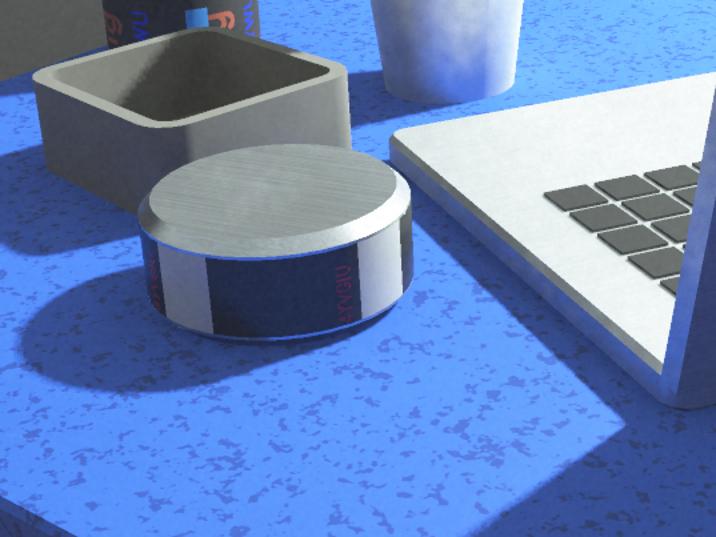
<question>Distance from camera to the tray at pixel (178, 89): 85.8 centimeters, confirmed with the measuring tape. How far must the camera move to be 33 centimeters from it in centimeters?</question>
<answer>52.8 centimeters.</answer>
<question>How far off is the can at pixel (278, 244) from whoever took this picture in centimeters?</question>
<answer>58.9 centimeters.</answer>
